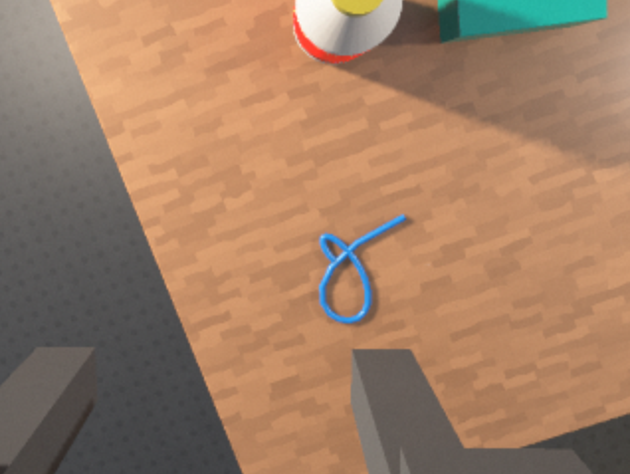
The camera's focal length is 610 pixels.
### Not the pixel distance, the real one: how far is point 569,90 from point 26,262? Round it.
115 centimetres or so.

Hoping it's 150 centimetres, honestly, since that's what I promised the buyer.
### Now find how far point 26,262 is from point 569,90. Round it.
I'd say 115 centimetres.

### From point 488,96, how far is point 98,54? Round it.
It comes to 31 centimetres.

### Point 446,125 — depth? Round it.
I'd estimate 50 centimetres.

